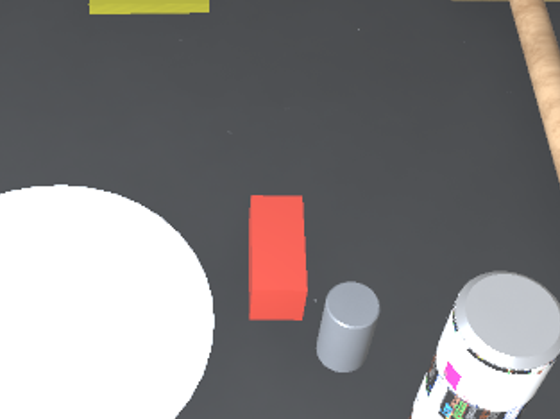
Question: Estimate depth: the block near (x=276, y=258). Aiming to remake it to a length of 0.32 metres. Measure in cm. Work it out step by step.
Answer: Physical span ≈ 7.7 cm
Edges: (278, 196), (278, 319)
Span in pixels = 319 − 196 = 123 px
Focal length ≈ 1010 px
Depth = focal length × physical span ÷ span in pixels = 1010 × 7.7 ÷ 123 = 63.2 cm
